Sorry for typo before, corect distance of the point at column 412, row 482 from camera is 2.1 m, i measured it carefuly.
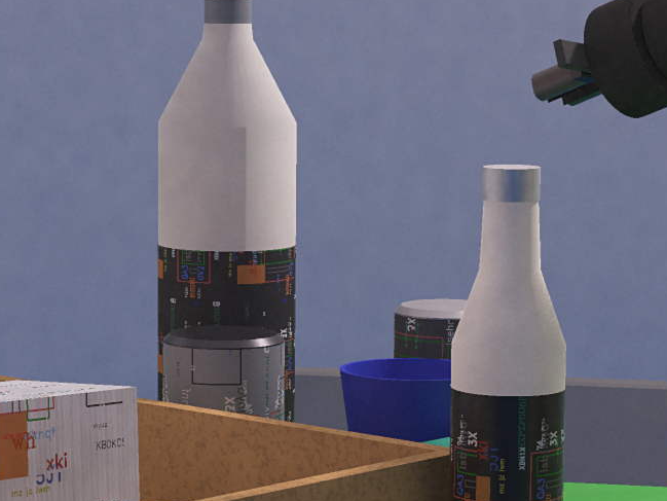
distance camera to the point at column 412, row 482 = 2.1 m.
